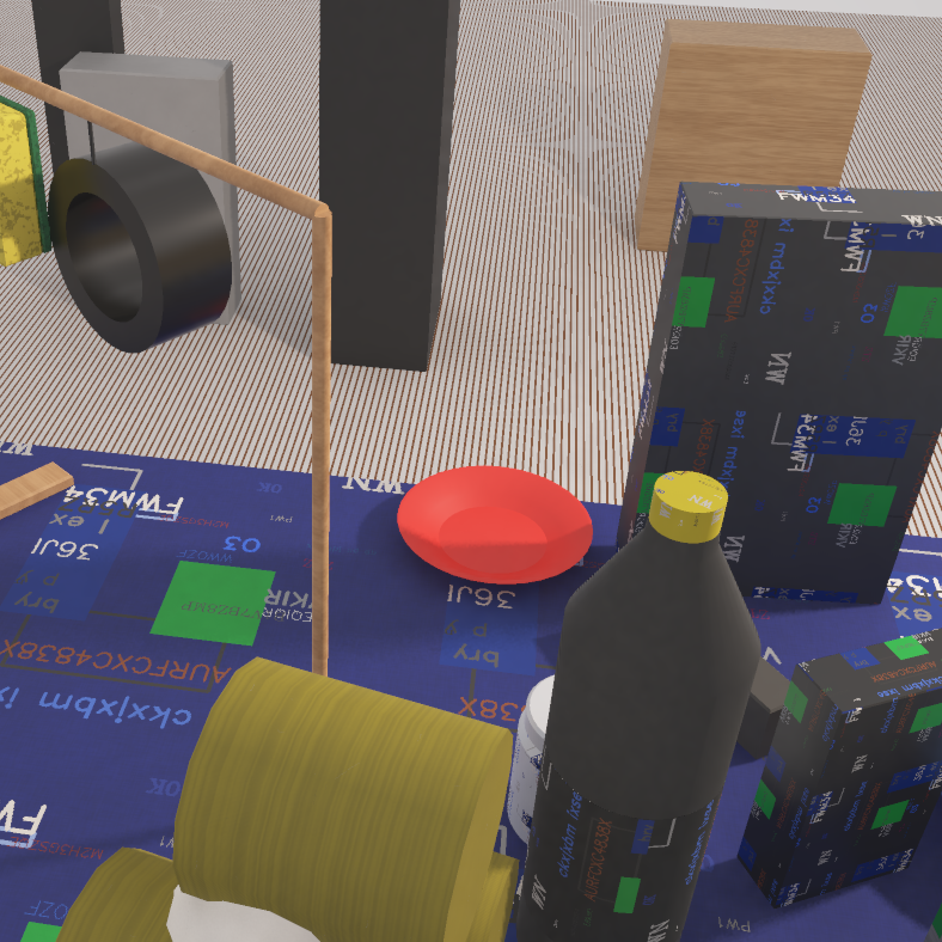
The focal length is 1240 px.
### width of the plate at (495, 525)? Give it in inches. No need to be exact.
6

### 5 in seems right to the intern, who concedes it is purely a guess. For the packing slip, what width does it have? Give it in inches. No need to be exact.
6

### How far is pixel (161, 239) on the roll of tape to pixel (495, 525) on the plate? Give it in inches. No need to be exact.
17

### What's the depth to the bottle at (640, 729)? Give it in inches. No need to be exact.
21

